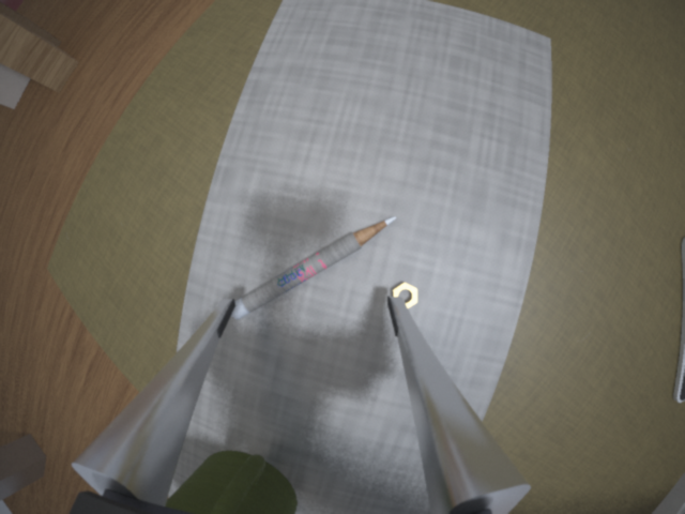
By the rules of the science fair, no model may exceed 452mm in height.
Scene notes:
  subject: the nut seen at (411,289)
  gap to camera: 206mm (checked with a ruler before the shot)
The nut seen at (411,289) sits 206mm from the camera.
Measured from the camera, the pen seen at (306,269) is 210mm away.
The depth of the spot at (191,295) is 233mm.
